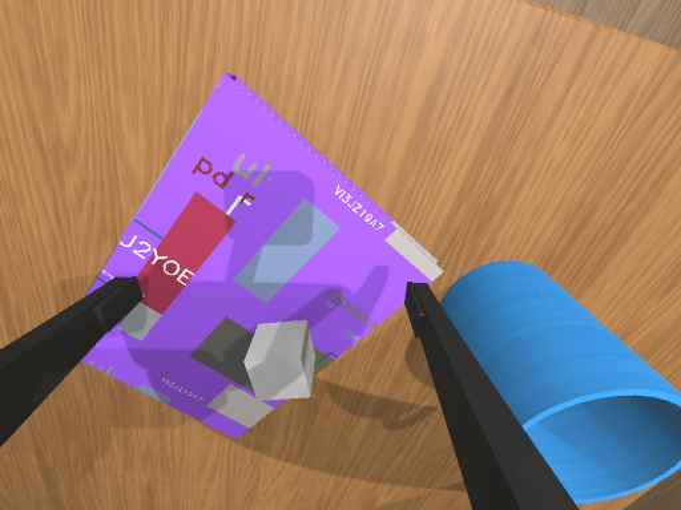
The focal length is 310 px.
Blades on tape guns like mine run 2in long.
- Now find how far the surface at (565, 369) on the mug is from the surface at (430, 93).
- 5in
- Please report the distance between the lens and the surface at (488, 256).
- 7in
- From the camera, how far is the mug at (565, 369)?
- 4in
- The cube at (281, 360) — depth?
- 6in
